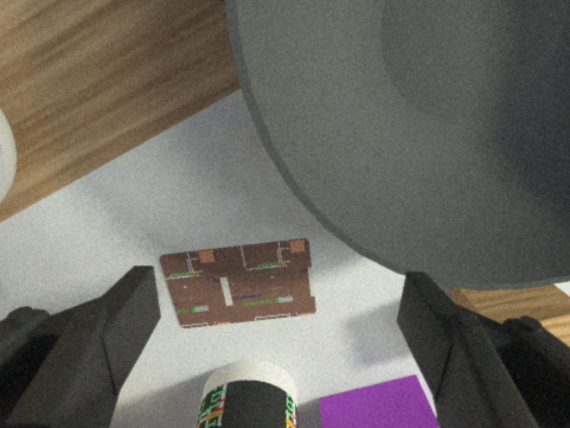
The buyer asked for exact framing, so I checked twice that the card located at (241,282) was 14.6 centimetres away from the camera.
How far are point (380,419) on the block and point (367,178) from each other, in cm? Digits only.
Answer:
12.7
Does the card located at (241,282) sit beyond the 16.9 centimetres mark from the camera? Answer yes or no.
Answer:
no
